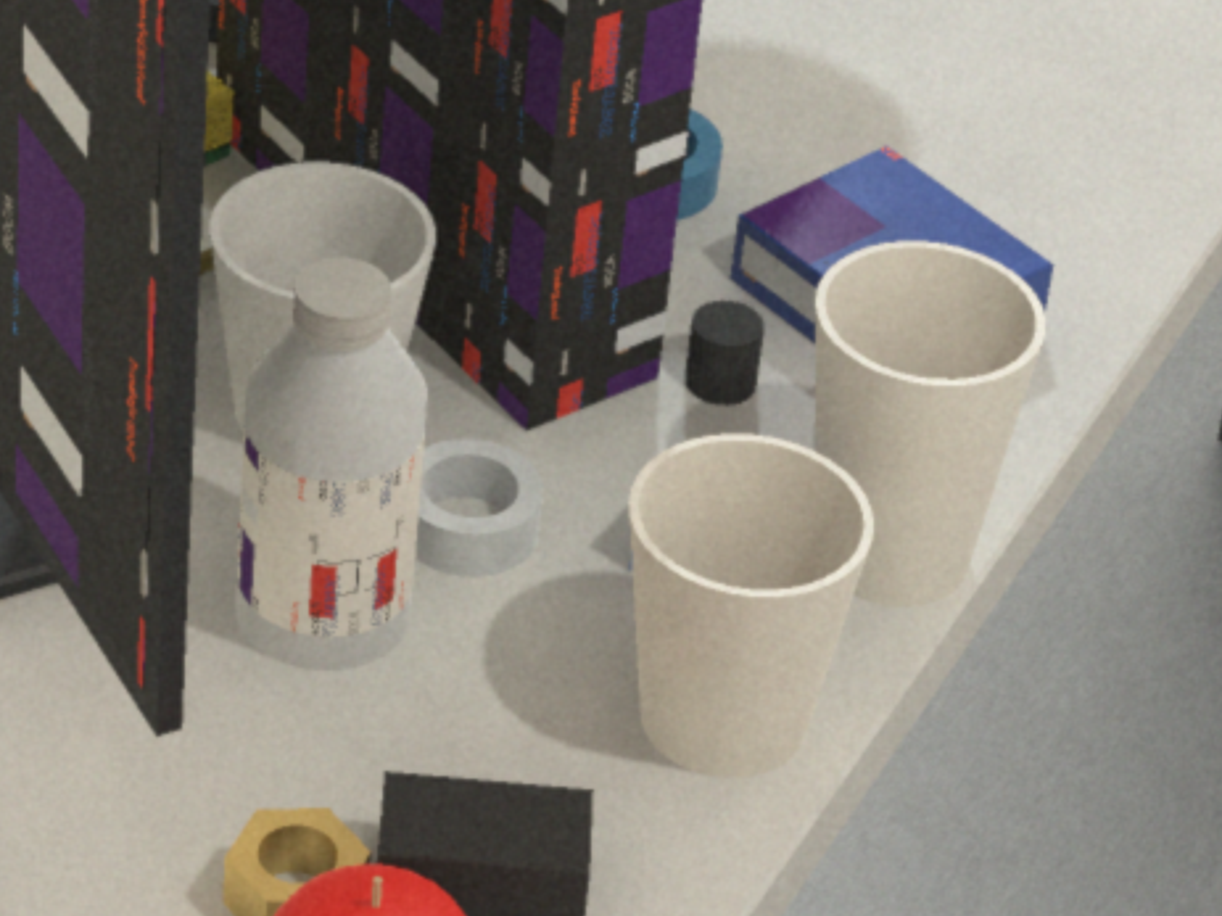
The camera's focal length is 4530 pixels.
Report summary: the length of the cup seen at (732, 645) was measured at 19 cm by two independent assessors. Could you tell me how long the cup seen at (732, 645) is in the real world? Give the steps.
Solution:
Real span: about 19.0 cm (given)
Answer: 19.0 cm
